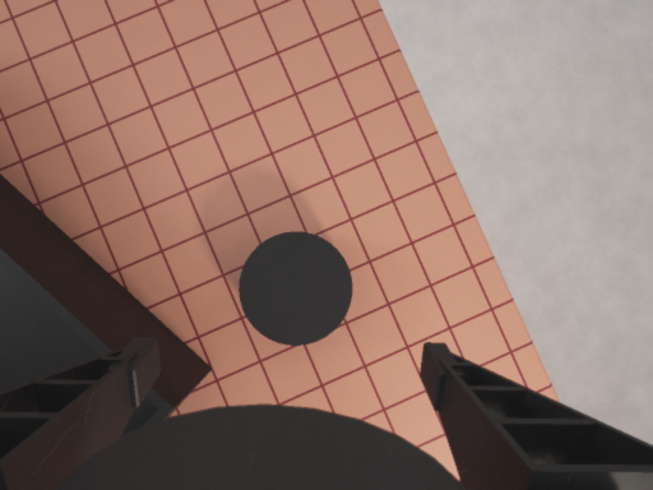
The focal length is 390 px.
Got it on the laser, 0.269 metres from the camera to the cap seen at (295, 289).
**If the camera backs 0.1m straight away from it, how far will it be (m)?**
0.369

